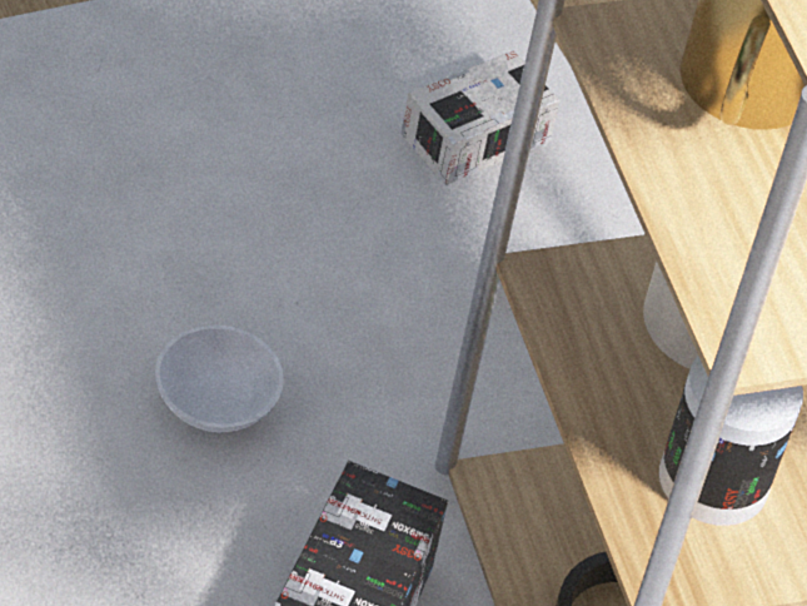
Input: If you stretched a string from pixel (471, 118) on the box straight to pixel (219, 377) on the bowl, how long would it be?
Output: 28 centimeters
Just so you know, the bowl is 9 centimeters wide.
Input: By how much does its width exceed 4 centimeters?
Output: 5 centimeters
